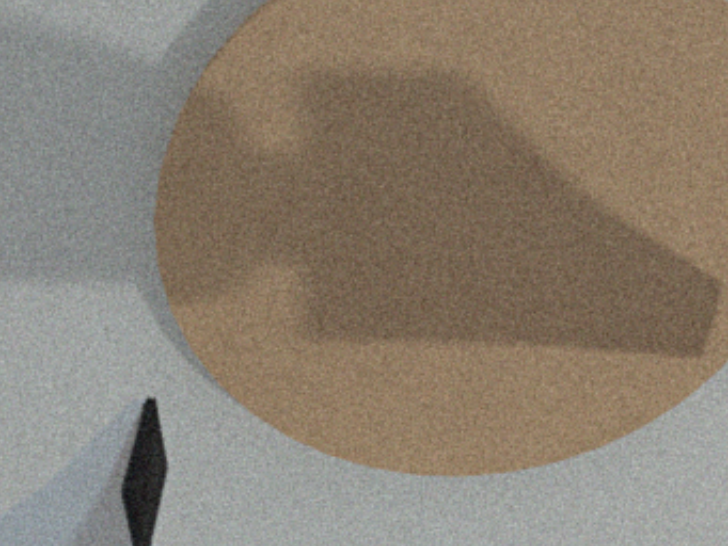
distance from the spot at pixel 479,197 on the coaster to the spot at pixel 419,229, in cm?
~1.1 centimeters.
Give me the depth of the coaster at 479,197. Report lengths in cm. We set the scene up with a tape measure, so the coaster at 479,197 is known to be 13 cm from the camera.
13 centimeters.
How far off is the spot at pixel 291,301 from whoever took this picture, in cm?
~14.1 centimeters.
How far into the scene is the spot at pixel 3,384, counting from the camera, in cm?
~15.5 centimeters.
